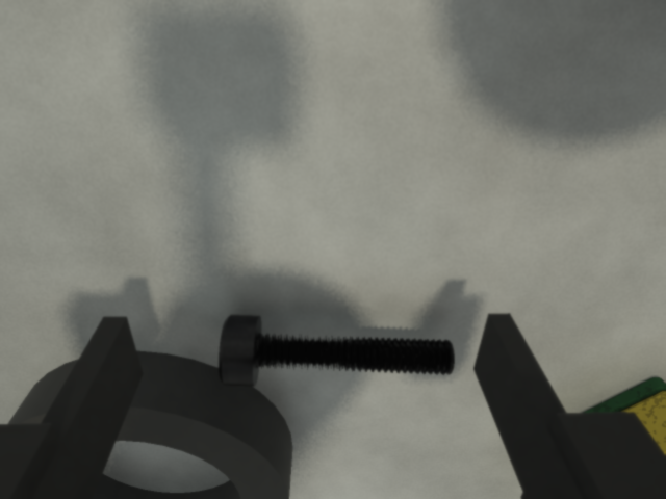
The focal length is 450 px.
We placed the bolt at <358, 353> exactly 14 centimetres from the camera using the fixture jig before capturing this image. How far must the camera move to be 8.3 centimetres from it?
5.7 centimetres
